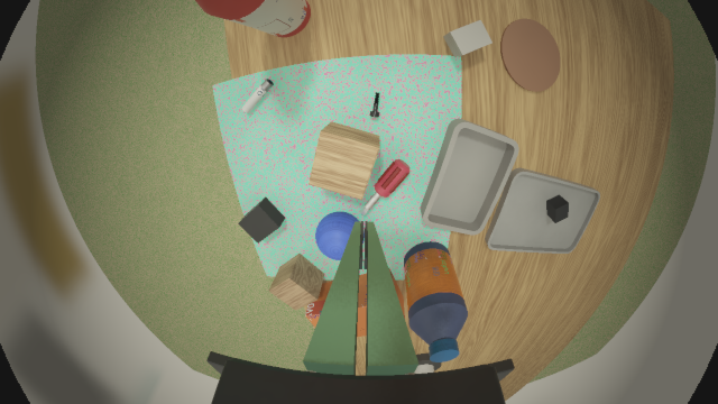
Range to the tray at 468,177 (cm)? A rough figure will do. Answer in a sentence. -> The camera sees the tray at 468,177 at a depth of 25 cm.
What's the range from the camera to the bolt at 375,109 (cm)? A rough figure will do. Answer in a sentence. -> Seen from the camera, the bolt at 375,109 lies at a depth of 22 cm.
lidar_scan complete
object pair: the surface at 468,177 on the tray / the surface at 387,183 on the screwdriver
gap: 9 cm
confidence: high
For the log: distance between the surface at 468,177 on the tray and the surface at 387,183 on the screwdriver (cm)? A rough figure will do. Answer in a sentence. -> The surface at 468,177 on the tray and the surface at 387,183 on the screwdriver are 9 cm apart.
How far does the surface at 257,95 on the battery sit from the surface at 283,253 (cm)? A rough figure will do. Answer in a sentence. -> The 3D distance between the surface at 257,95 on the battery and the surface at 283,253 comes to 20 cm.
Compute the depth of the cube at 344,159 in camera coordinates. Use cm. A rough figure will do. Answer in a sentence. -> The cube at 344,159 has a depth from the camera of 19 cm.
